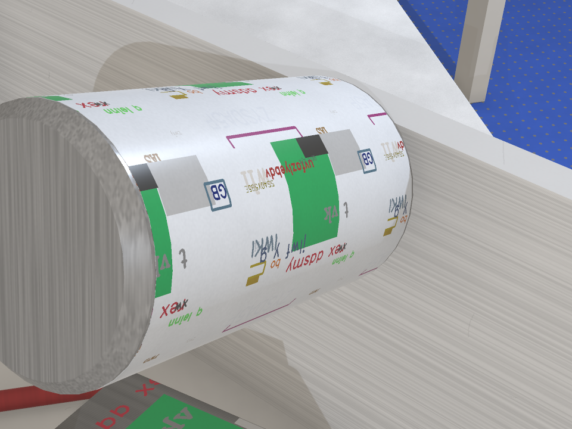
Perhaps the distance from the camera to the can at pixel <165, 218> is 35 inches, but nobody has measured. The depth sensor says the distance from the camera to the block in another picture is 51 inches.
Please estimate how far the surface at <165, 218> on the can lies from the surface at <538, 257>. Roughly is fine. 5 inches
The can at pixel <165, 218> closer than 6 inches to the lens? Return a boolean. false
